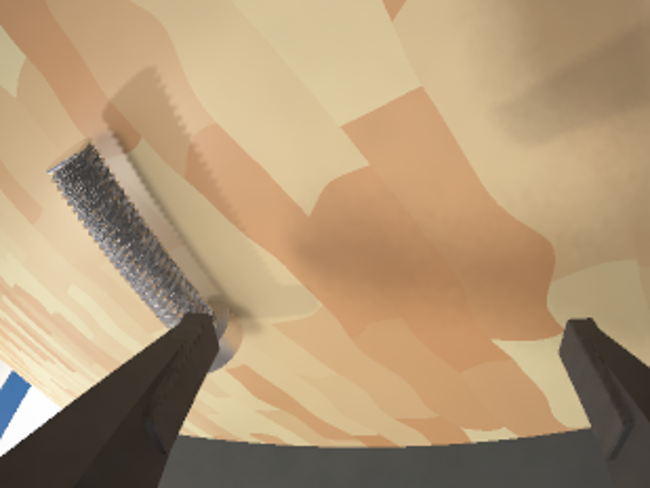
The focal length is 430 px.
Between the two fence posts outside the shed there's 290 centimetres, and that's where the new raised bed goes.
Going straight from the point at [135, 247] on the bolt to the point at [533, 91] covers 12.8 centimetres.
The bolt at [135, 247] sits 13.8 centimetres from the camera.
